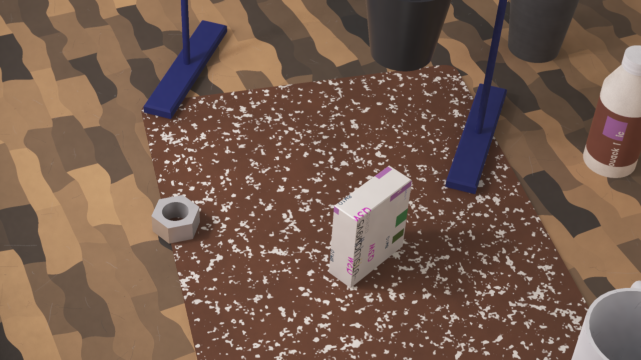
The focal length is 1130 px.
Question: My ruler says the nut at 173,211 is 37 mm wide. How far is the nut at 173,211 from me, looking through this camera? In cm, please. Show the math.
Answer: Real size = 3.7 cm (as stated)
Opposite edges: (152, 223), (199, 214)
Size in pixels = sqrt((199 - 152)^2 + (223 - 214)^2) = 48 px
Depth = focal length * real size / size in pixels = 1130 * 3.7 / 48 = 87.1 cm
